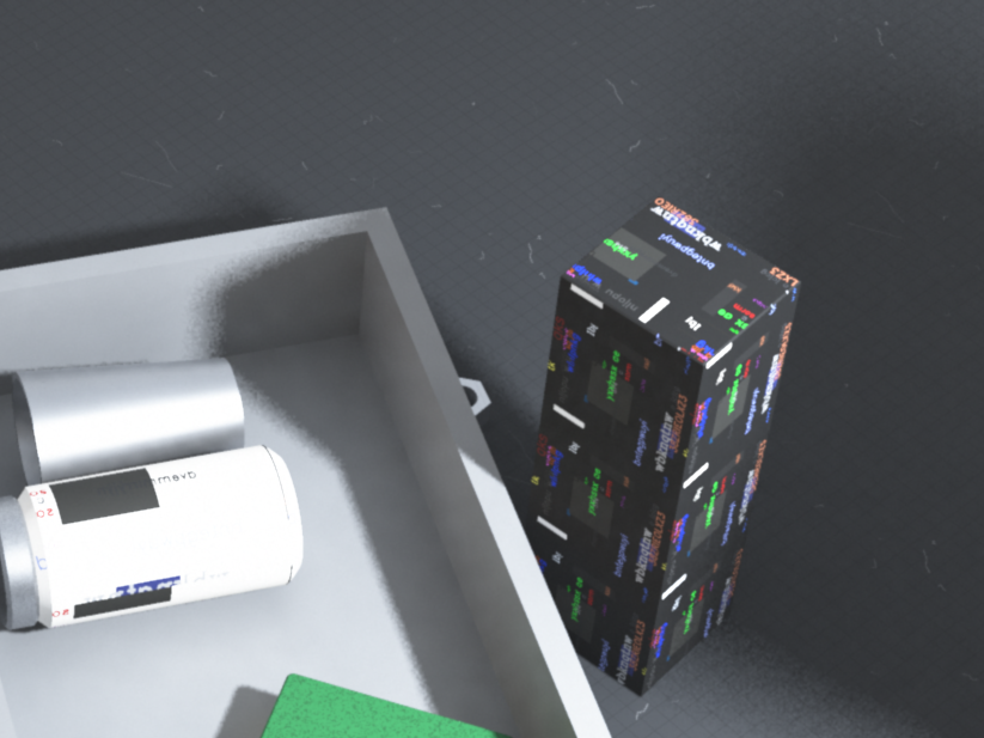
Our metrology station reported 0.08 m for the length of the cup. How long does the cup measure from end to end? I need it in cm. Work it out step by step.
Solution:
True size = 8.0 cm (as stated)
Answer: 8.0 cm
